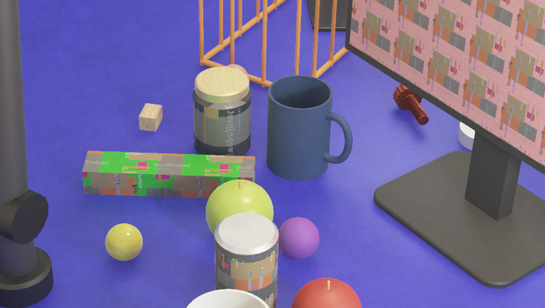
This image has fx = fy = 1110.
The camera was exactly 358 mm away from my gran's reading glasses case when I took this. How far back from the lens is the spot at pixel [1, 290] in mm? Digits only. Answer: 1199
